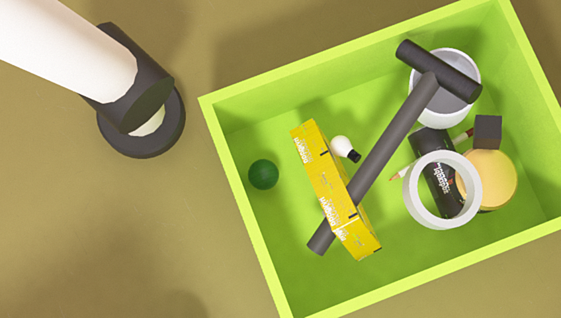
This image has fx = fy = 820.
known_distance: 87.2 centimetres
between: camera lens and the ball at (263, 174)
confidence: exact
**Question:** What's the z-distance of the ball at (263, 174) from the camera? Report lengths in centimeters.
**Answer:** 87.2

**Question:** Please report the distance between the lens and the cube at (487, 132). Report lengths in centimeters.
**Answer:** 81.9

